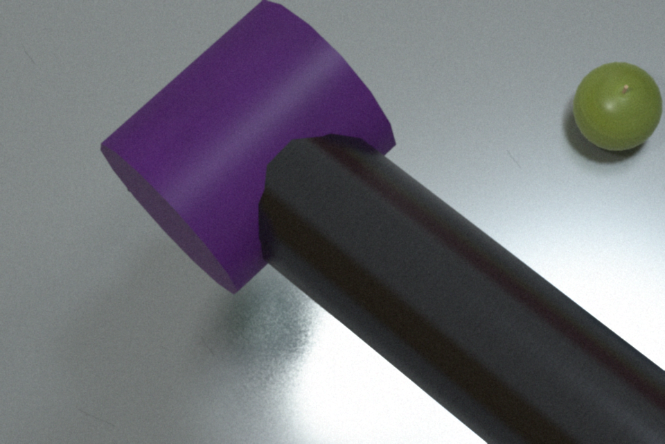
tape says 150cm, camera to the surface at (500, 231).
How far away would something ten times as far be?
1500cm.
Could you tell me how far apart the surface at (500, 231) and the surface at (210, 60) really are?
About 66cm.
